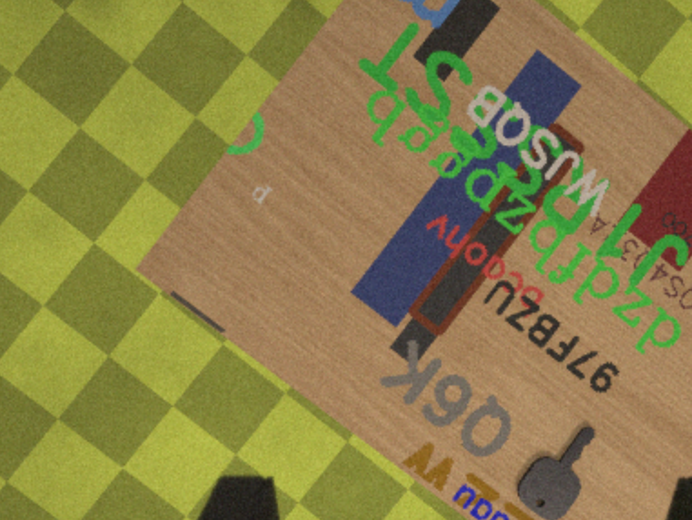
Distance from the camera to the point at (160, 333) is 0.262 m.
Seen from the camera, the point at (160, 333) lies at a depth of 0.262 m.
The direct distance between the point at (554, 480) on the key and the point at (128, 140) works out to 0.242 m.
